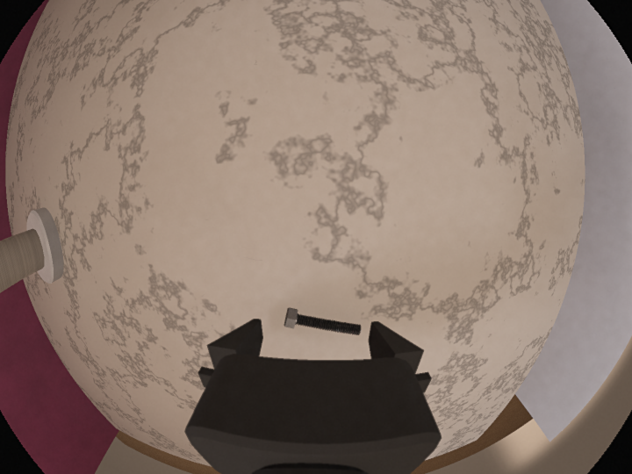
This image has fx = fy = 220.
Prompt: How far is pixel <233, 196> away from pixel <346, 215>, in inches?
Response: 2.6 inches

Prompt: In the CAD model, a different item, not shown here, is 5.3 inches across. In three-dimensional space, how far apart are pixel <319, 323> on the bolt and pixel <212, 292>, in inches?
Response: 3 inches

